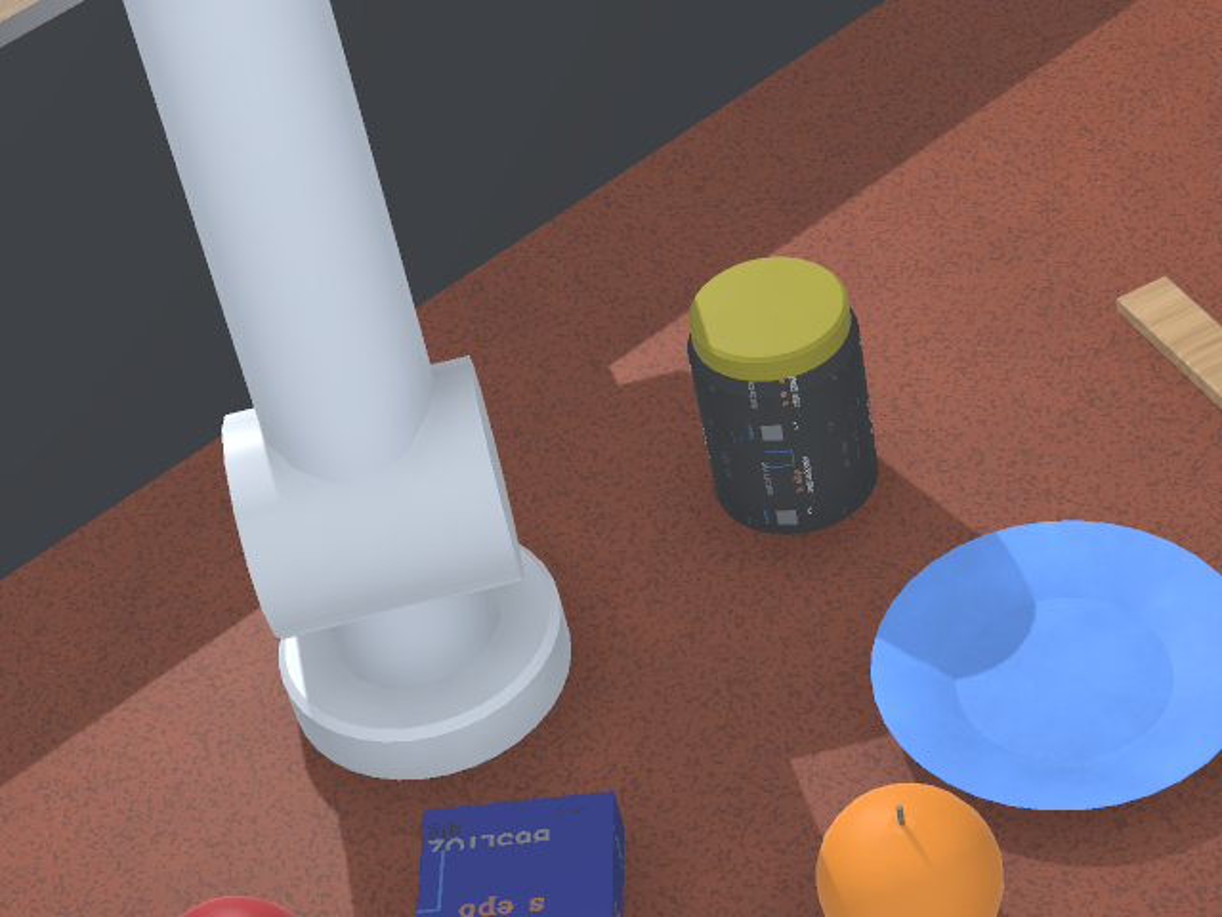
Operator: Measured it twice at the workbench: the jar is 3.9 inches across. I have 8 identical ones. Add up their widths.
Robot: It works out to 31.2 inches.
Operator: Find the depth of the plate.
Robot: 56 inches.
